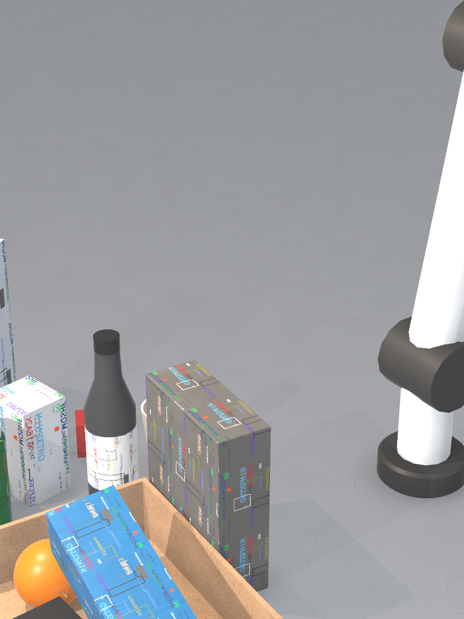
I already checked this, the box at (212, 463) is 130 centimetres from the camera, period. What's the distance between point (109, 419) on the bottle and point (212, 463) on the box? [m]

0.19 m

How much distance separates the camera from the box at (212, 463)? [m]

That's 1.3 m.

